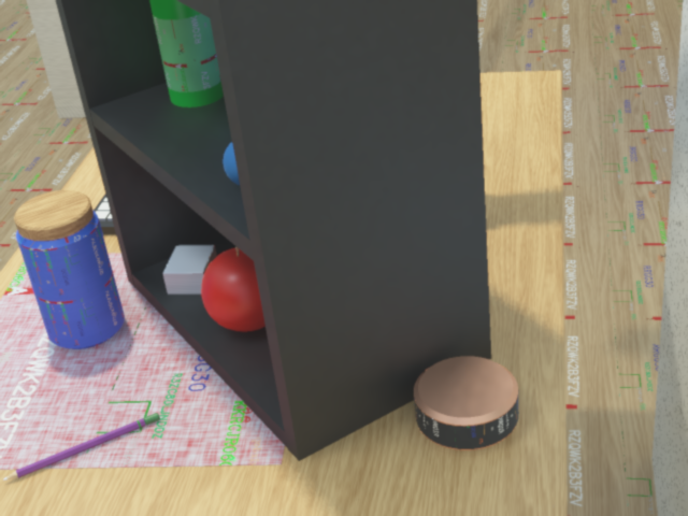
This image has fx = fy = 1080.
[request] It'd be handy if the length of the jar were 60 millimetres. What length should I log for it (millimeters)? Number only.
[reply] 151
